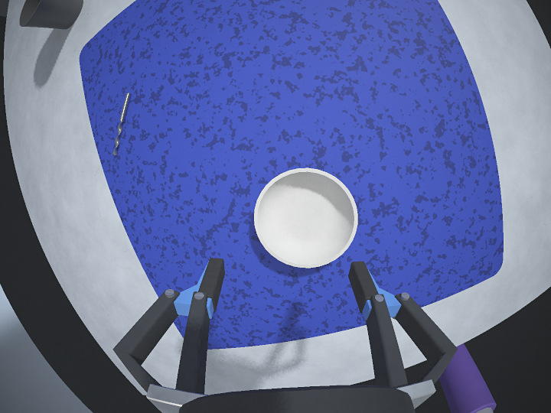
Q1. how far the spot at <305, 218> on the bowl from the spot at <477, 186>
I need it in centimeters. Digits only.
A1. 17.4

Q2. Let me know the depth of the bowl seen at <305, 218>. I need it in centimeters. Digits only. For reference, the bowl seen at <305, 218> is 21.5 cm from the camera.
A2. 21.5

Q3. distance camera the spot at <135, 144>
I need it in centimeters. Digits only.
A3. 23.1

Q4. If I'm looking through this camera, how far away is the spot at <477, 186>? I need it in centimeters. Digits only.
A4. 18.2

